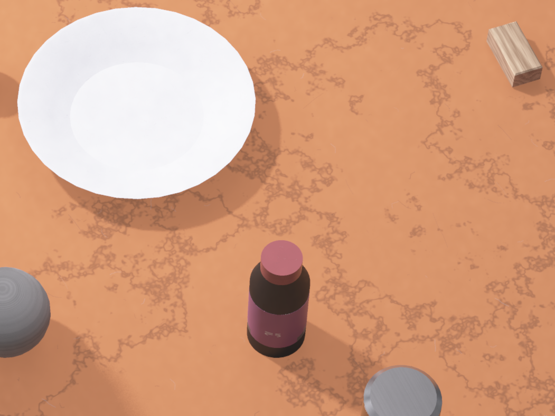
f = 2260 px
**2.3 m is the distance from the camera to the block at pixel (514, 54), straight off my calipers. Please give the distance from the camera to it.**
2.3 m

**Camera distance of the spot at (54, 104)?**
Approximately 2.26 m

